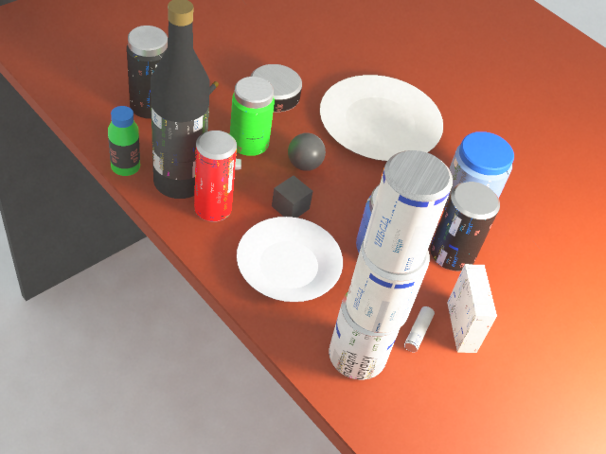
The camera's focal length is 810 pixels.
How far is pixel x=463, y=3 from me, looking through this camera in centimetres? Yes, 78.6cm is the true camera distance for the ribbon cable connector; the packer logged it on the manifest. It's about 156.4 cm away.
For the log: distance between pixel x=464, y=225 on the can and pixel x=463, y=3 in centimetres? It comes to 67 cm.
